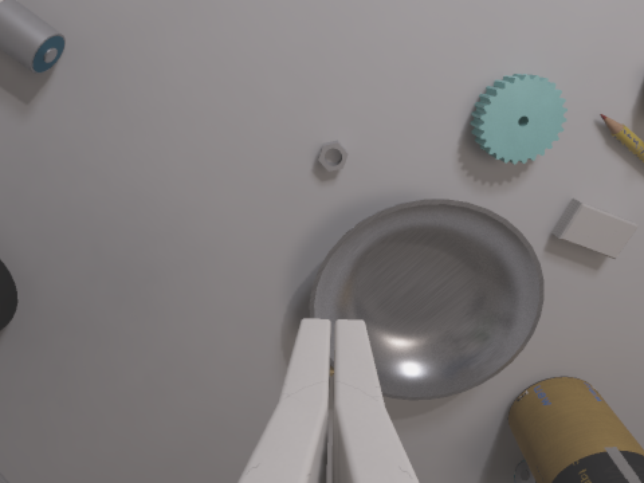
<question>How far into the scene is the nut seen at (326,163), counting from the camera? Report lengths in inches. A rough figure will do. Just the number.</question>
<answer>10</answer>
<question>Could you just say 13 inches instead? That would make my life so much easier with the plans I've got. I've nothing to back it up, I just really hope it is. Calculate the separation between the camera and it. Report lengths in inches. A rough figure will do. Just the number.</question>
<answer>10</answer>
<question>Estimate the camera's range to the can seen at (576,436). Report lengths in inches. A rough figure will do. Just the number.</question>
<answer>11</answer>
